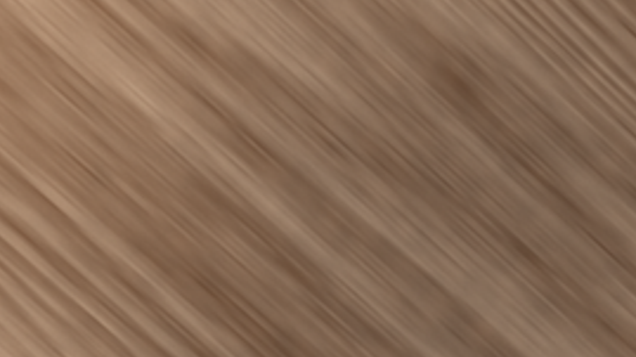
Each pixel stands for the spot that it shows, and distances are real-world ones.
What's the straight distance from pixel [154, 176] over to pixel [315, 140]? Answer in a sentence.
I get 41 millimetres.
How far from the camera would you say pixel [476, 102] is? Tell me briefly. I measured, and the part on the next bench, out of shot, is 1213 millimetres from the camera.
Roughly 339 millimetres.
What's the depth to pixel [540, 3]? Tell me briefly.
Around 344 millimetres.
